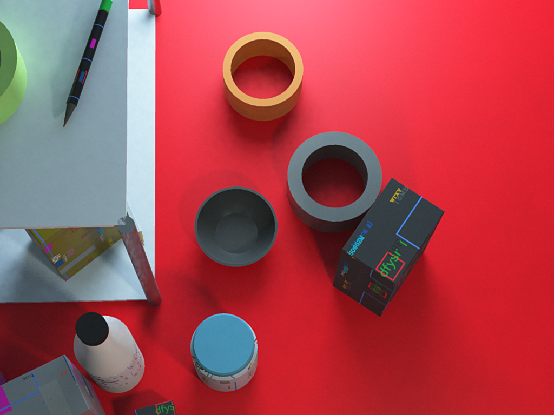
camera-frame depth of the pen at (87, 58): 113.6 centimetres.
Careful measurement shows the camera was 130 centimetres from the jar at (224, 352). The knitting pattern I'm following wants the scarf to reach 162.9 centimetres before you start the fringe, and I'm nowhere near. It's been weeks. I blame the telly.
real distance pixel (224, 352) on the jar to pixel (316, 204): 21.8 centimetres.
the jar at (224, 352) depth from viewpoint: 130 centimetres.
